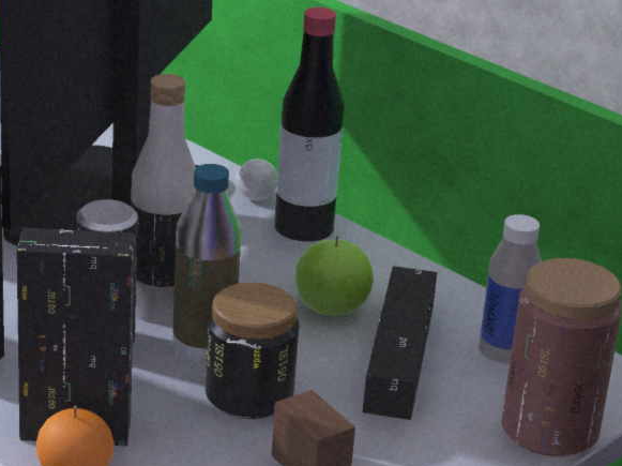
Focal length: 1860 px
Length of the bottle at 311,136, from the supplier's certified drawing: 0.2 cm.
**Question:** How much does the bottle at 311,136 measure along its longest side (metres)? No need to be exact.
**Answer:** Roughly 0.2 m. The 0.2 cm figure must have the wrong number or unit.

